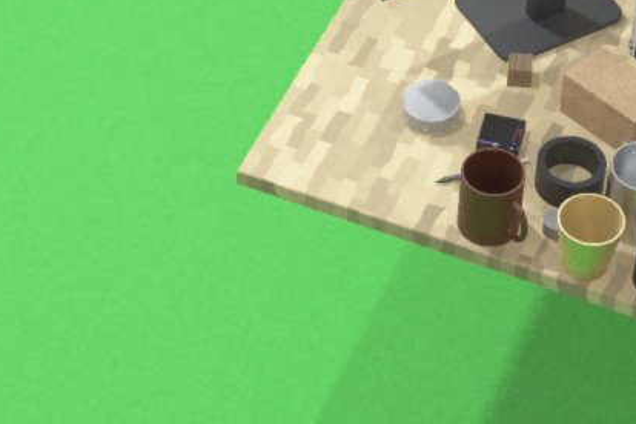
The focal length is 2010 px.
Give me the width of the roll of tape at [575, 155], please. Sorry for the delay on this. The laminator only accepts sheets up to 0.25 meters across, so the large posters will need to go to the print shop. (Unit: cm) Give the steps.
Depth ≈ 279.6 cm
Edges: (535, 172), (604, 172)
Size in the image = 604 − 535 = 69 px
Real size = depth × size in the image / focal length = 279.6 × 69 / 2010 = 9.6 cm
